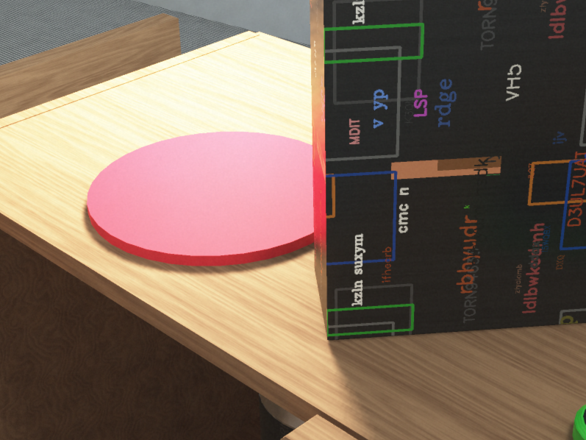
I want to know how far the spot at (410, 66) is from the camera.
0.282 m
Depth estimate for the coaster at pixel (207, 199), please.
0.393 m
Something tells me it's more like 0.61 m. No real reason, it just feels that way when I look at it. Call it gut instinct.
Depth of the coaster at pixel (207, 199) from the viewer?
0.393 m
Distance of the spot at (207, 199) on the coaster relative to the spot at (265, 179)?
0.025 m
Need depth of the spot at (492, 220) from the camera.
0.307 m
